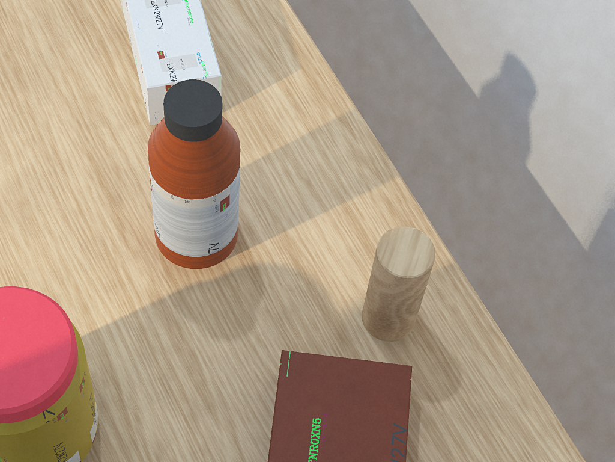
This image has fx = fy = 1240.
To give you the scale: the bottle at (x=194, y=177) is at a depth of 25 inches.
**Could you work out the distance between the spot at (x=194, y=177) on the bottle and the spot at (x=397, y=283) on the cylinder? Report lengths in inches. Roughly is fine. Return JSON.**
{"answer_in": 5}

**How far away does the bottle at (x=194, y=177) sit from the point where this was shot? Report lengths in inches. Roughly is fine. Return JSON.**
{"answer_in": 25}

